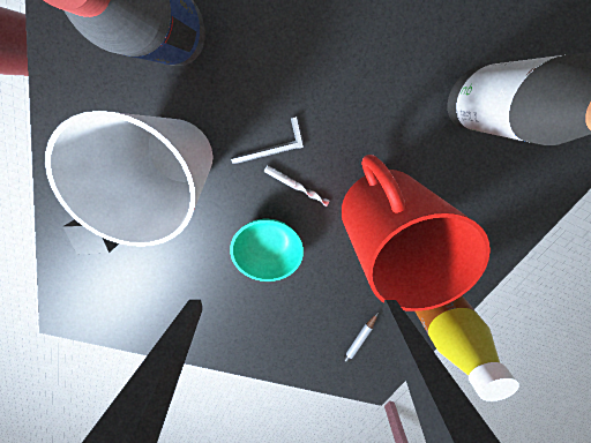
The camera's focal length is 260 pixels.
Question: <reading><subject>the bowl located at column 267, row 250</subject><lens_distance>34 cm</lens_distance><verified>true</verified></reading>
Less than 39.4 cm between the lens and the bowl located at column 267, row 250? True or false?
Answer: True.

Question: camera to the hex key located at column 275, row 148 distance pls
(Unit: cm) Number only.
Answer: 27.8

